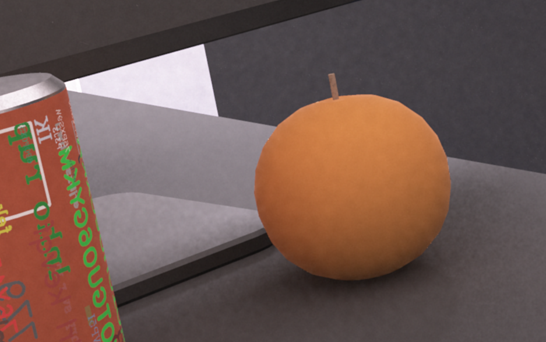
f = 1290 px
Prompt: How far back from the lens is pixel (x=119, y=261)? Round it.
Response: about 58 centimetres

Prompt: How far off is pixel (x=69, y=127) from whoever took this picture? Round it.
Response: about 44 centimetres

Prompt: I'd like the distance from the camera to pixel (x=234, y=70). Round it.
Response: about 162 centimetres

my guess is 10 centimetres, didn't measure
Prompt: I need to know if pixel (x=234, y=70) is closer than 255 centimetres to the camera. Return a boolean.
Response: true

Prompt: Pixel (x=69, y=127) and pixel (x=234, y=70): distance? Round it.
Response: about 119 centimetres

